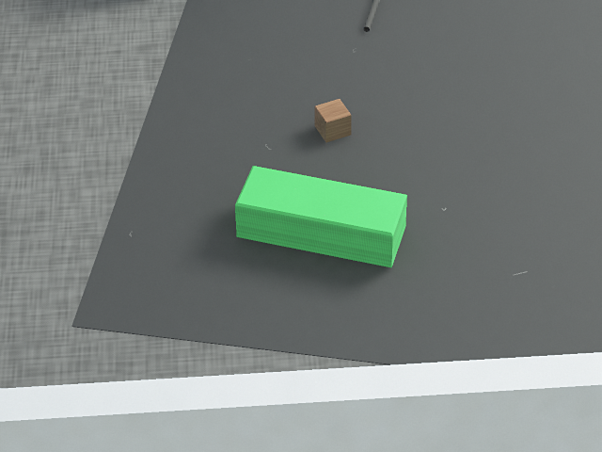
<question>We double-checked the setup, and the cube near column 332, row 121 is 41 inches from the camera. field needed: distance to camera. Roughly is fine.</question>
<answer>41 inches.</answer>
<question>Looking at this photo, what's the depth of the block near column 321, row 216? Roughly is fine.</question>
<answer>38 inches.</answer>
